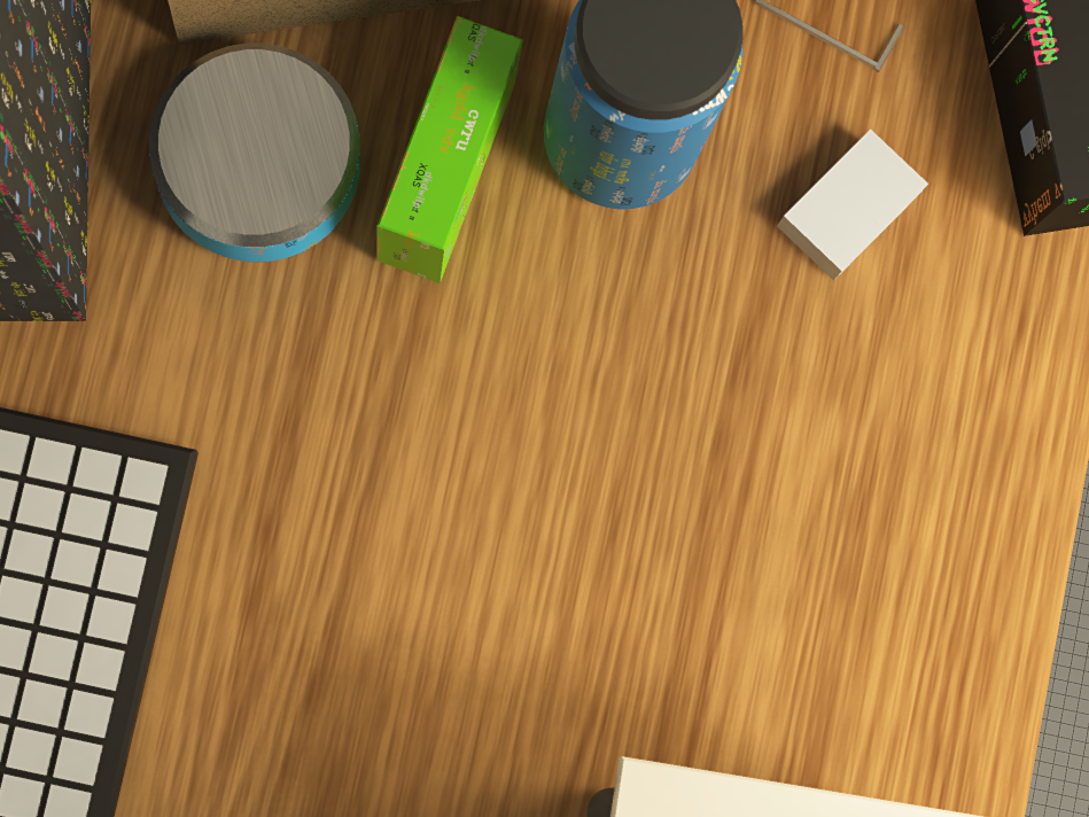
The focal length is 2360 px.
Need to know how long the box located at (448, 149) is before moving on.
~10.3 centimeters

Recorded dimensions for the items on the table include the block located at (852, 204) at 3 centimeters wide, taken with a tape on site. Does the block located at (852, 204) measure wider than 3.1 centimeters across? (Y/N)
N

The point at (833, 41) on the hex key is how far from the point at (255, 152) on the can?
~23.1 centimeters

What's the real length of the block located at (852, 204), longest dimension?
~5.1 centimeters

